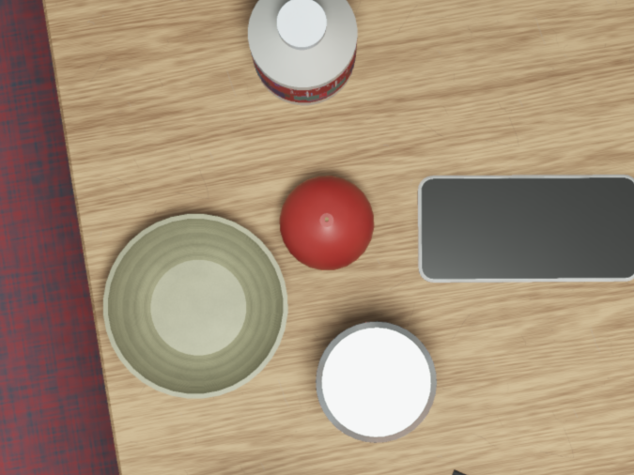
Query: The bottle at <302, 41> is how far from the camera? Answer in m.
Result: 1.37 meters
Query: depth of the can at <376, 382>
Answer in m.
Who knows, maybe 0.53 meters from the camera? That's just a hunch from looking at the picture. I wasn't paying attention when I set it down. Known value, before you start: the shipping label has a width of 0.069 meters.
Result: 1.38 meters
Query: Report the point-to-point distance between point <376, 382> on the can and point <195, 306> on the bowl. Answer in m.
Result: 0.17 meters
